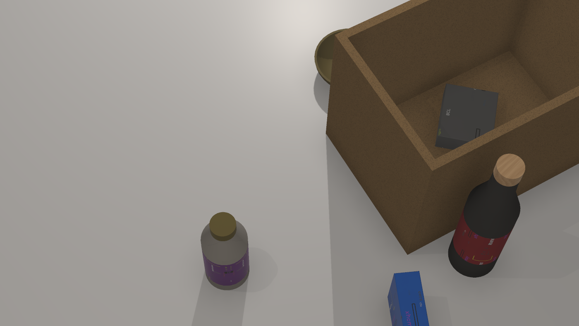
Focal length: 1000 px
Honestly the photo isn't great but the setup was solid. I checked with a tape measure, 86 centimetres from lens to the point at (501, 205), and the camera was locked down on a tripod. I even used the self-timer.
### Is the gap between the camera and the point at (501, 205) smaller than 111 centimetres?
Yes.

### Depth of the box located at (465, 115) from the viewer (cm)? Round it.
Depth: 103 centimetres.

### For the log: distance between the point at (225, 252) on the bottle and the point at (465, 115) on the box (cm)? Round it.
It comes to 30 centimetres.

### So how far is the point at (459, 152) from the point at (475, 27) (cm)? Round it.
It comes to 22 centimetres.

